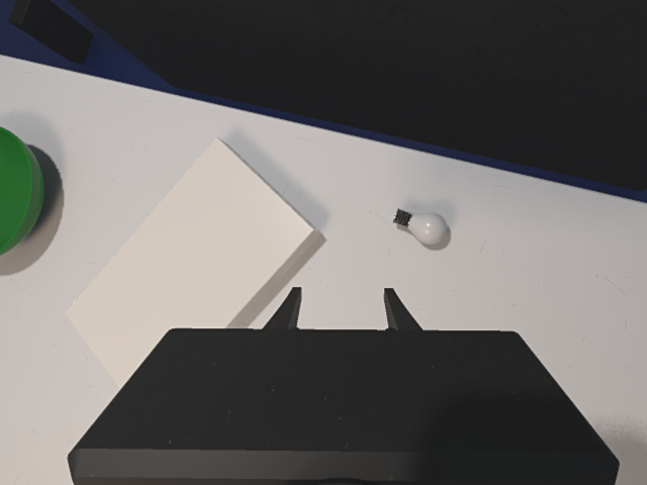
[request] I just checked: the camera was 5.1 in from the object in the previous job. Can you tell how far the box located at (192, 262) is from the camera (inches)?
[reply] 12.1 in
